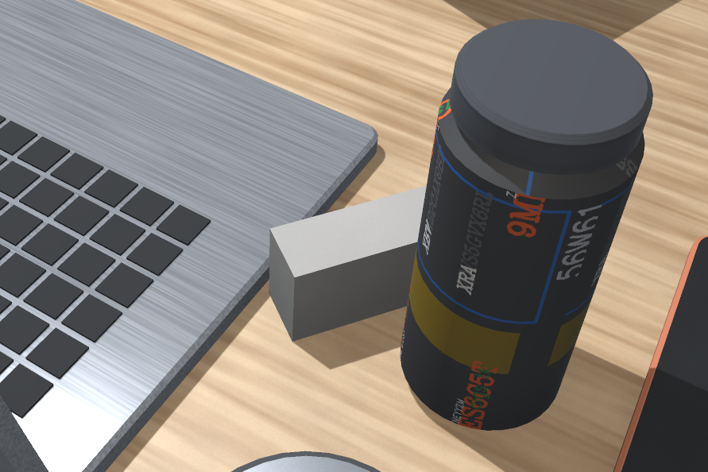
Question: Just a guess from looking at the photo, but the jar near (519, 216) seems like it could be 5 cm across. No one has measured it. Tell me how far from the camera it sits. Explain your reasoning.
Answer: Actual size ~ 5.7 cm
Endpoints: (425, 192), (606, 255)
Apparent size = sqrt((606 - 425)**2 + (255 - 192)**2) = 192 px
Focal length ~ 1010 px
Depth = focal length * actual size / apparent size = 1010 * 5.7 / 192 = 30.0 cm
